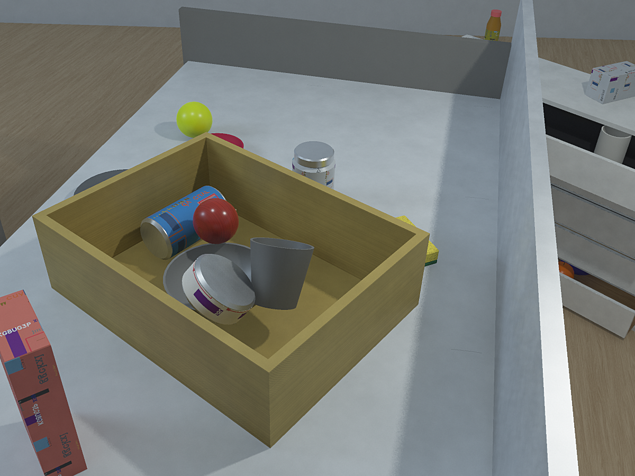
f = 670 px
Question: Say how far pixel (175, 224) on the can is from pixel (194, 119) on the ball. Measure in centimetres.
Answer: ~34.4 centimeters

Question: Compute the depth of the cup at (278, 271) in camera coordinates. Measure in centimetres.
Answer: ~78.2 centimeters

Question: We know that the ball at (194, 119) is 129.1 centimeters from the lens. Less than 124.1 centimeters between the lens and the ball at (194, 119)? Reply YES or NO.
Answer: NO

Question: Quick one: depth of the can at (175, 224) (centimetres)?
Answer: ~99.2 centimeters

